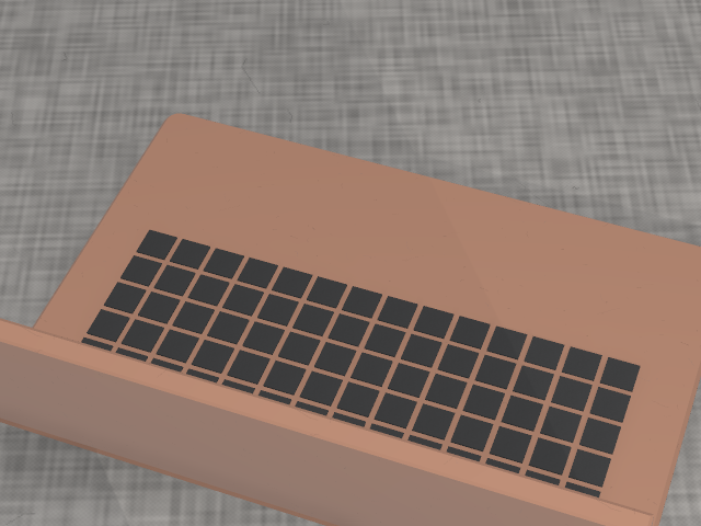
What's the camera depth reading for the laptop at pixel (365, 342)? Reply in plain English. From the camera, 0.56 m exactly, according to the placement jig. It's 0.56 m.
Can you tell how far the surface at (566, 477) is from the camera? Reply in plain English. That's 0.522 m.
